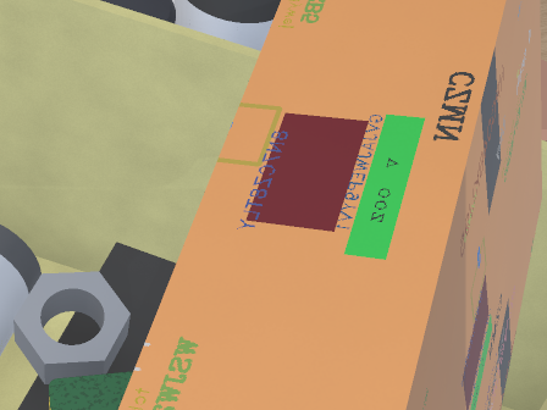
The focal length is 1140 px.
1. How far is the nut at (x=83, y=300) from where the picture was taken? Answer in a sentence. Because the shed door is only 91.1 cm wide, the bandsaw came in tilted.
I'd say 46 cm.
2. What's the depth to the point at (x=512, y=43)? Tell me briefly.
Around 31.9 cm.
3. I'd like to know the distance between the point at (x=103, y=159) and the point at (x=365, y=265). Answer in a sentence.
I'd say 30.7 cm.
